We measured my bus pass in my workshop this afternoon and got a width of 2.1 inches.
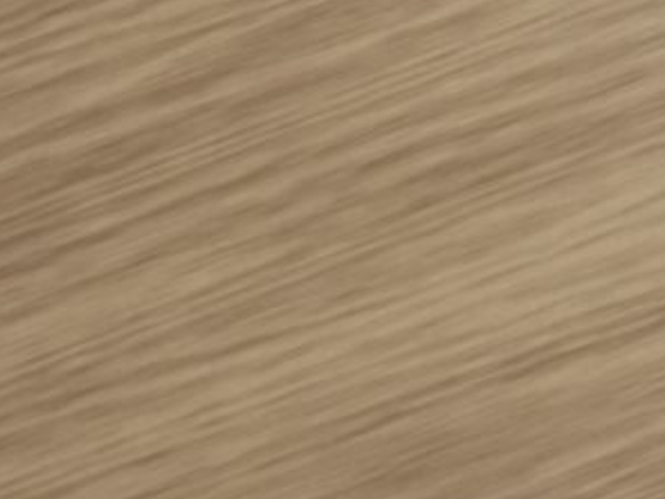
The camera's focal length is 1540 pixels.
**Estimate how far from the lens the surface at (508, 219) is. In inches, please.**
17.1 inches

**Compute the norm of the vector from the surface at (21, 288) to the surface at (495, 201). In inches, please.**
5.2 inches

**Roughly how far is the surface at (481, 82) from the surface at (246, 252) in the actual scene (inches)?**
3.2 inches

